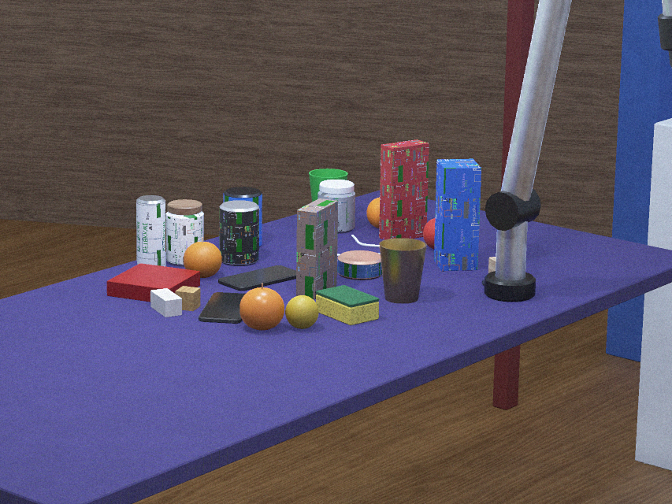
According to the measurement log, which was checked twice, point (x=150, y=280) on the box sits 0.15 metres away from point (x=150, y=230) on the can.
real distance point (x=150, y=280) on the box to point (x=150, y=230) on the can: 0.15 metres
